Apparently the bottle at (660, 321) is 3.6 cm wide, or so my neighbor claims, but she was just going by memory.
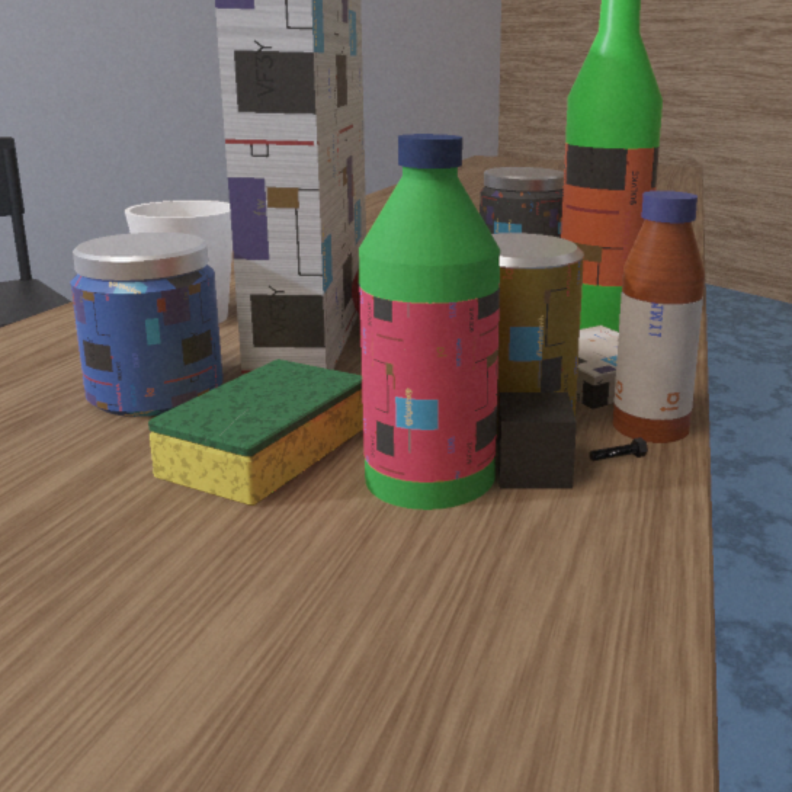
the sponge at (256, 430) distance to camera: 38.9 cm
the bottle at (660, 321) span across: 4.4 cm
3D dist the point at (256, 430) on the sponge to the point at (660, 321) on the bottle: 22.1 cm
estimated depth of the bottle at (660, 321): 44 cm
